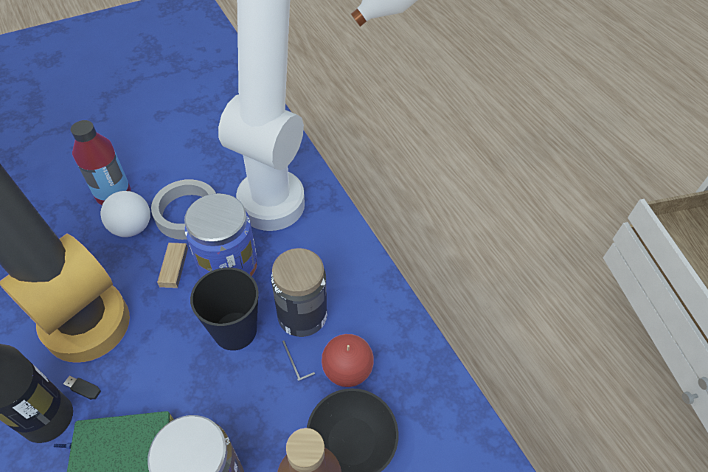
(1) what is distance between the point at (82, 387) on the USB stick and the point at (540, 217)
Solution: about 140.6 cm
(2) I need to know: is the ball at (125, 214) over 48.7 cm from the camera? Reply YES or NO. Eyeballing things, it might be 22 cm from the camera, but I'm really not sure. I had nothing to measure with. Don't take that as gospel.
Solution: YES
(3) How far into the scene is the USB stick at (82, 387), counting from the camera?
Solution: about 70.8 cm
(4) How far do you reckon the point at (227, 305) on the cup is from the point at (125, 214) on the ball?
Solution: about 19.9 cm
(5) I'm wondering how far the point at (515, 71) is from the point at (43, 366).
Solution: about 192.5 cm
